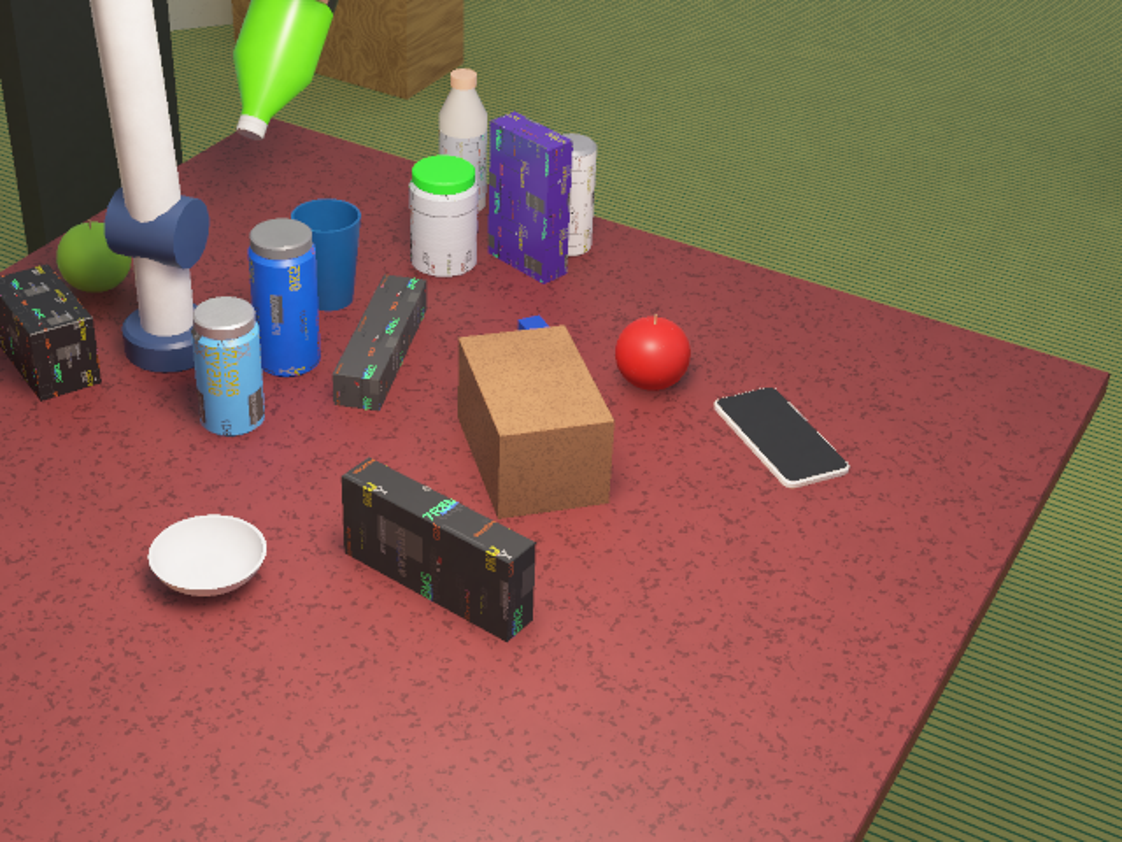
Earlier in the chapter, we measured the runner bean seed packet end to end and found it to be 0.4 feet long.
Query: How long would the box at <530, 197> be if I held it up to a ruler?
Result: I'd put the box at <530, 197> at 0.6 feet.
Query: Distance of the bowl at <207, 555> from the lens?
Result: Estimated at 5 feet.
